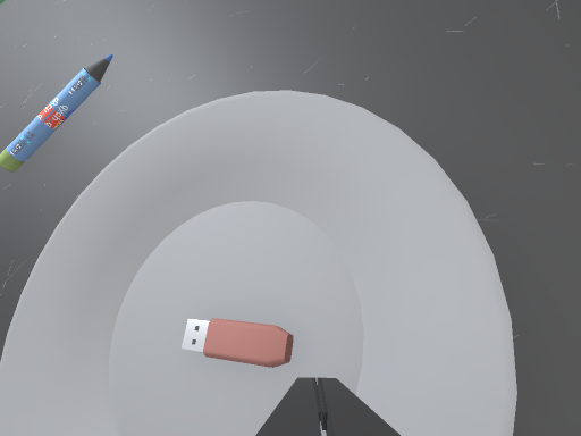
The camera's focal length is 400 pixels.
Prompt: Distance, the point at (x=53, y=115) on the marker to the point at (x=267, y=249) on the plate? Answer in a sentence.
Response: A straight line from the point at (x=53, y=115) on the marker to the point at (x=267, y=249) on the plate would be 7.8 in long.

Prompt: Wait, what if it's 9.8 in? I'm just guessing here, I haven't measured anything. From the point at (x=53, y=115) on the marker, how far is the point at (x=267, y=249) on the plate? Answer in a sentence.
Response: Taking depth into account, the point at (x=53, y=115) on the marker and the point at (x=267, y=249) on the plate are 7.8 in apart.

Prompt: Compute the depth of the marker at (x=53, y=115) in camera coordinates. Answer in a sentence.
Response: In camera coordinates, the marker at (x=53, y=115) has a depth of 10.5 in.

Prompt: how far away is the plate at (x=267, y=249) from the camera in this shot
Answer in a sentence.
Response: The distance between the lens and the plate at (x=267, y=249) is 6.5 in.

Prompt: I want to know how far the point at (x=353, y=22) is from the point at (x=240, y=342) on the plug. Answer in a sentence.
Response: A straight line from the point at (x=240, y=342) on the plug to the point at (x=353, y=22) would be 6.4 in long.

